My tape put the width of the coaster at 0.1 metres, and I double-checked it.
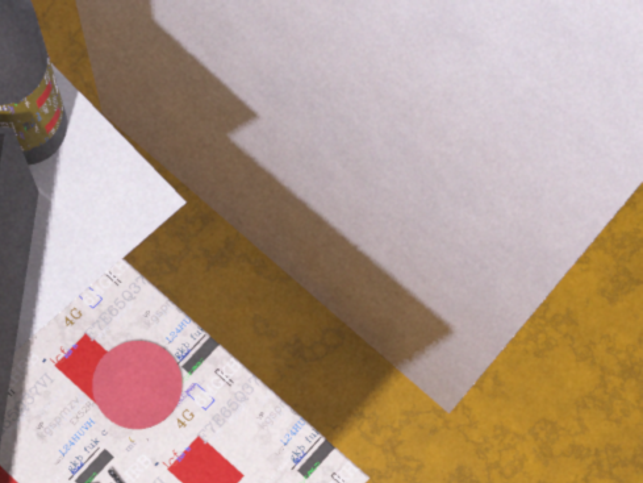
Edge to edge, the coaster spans 0.1 metres.
